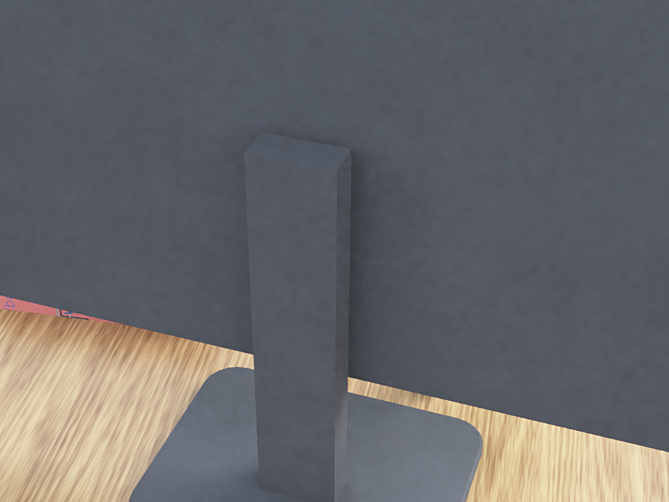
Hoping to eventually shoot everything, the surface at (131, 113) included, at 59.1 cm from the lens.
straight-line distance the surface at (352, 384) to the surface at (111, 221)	25.6 cm
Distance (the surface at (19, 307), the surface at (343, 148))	43.2 cm
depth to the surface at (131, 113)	70.2 cm
